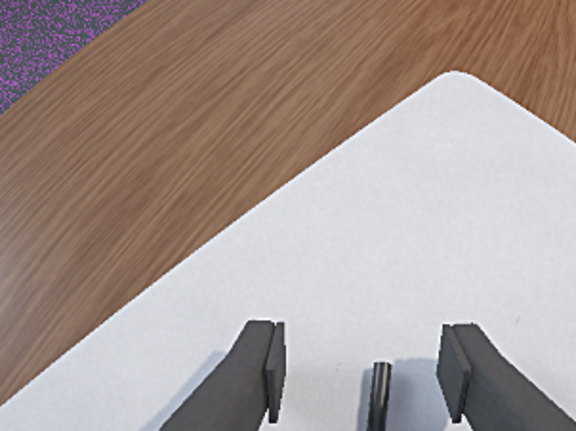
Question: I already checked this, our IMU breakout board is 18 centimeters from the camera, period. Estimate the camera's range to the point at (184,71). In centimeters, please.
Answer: 23.3 cm

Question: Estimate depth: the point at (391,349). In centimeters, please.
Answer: 14.3 cm

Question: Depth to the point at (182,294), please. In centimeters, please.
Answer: 15.9 cm

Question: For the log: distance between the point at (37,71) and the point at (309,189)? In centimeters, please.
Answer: 163.3 cm

